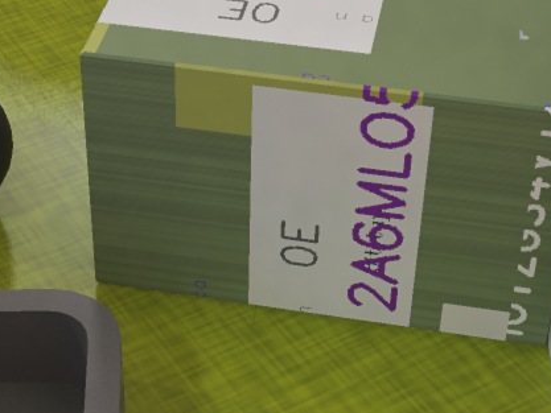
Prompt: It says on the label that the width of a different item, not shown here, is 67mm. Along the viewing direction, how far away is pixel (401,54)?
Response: Roughly 356mm.

